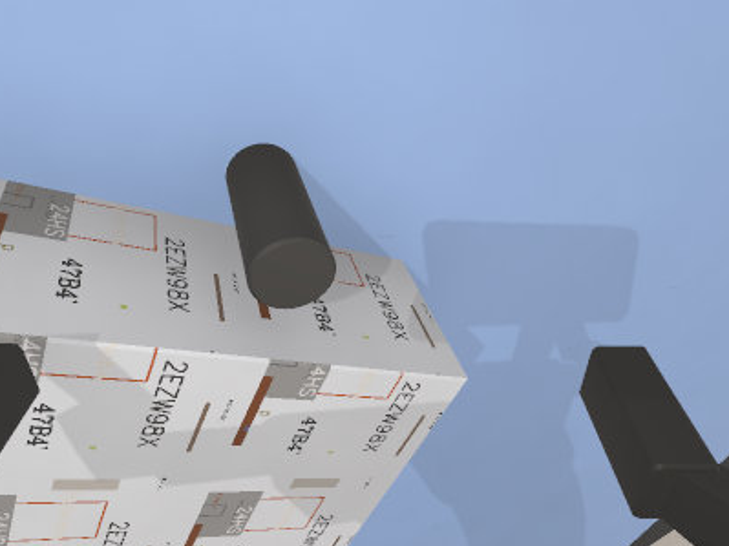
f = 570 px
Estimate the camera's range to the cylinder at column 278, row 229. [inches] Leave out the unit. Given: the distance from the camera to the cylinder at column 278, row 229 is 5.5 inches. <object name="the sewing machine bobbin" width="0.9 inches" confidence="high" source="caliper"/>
5.5
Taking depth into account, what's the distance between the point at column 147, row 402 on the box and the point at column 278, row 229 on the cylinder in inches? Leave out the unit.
2.2
